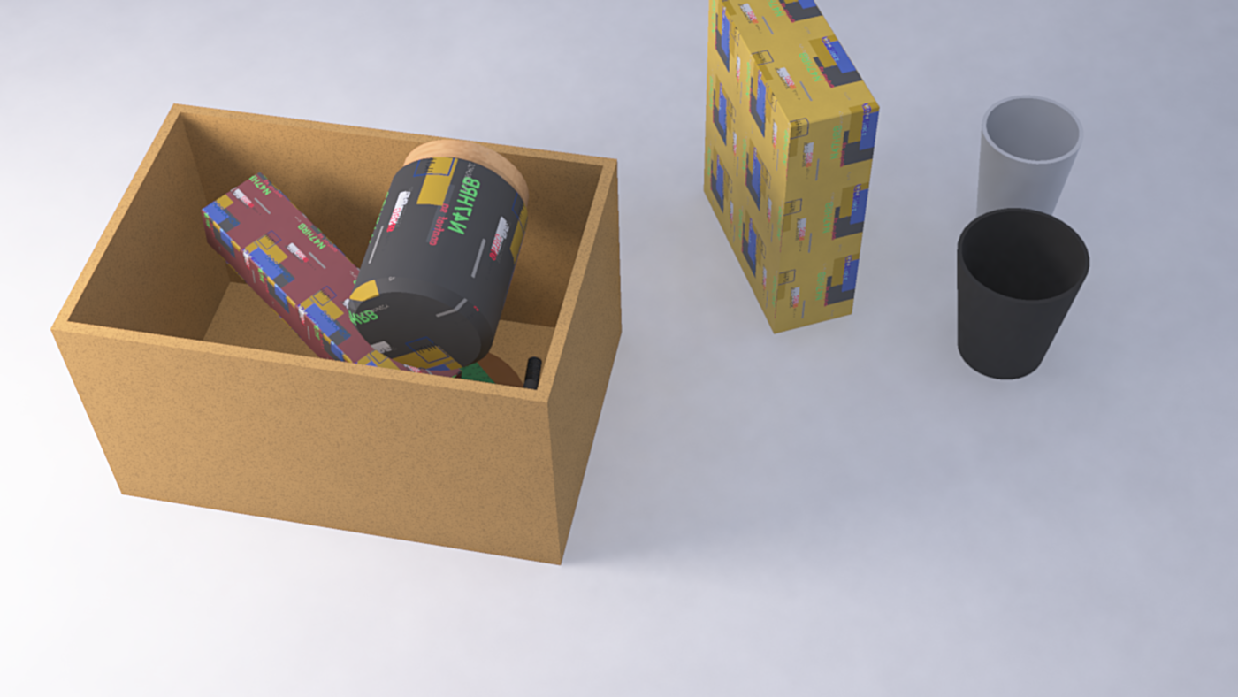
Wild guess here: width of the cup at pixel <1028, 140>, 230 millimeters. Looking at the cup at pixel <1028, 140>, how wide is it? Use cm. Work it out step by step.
Distance from the camera ≈ 115.8 cm
Edges: (979, 154), (1074, 160)
Apparent size = √((1074 − 979)² + (160 − 154)²) = 95 px
Focal length ≈ 1670 px
Real size = distance from the camera × apparent size / focal length = 115.8 × 95 / 1670 = 6.6 cm
